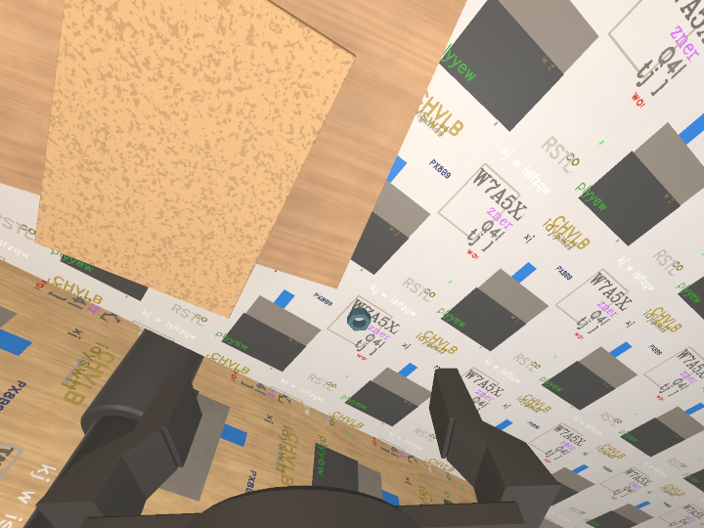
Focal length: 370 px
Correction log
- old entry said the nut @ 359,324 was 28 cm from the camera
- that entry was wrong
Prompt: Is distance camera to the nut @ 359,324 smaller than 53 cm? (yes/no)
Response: Yes

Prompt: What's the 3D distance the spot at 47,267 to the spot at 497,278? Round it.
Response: Approximately 39 cm

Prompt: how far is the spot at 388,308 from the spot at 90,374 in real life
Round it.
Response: Approximately 53 cm

